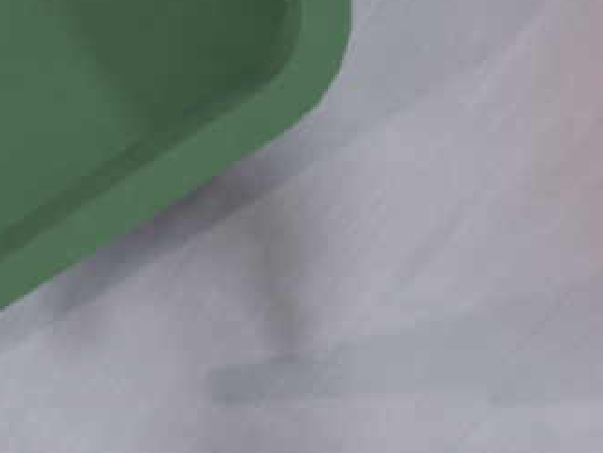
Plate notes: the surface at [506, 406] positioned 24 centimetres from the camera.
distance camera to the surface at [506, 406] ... 24 centimetres
